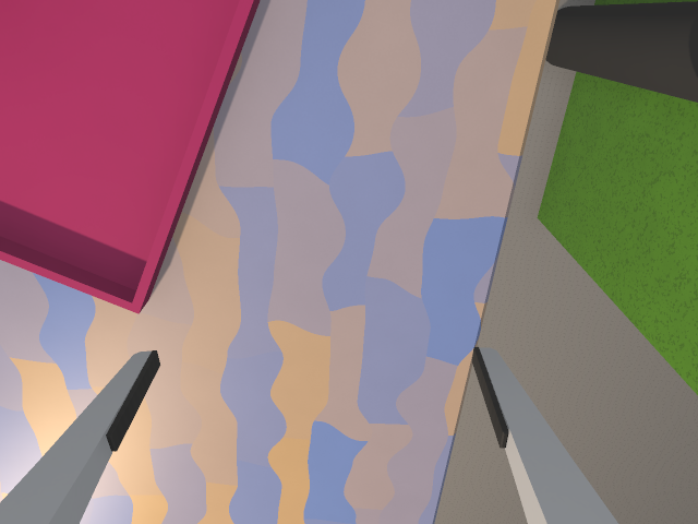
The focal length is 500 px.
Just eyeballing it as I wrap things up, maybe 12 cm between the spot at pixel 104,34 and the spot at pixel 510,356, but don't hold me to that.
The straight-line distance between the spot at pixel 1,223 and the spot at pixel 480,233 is 20.9 cm.
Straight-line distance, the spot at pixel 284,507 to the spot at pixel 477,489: 112.4 cm.
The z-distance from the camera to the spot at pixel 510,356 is 108.7 cm.
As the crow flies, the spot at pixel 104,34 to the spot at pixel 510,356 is 104.7 cm.
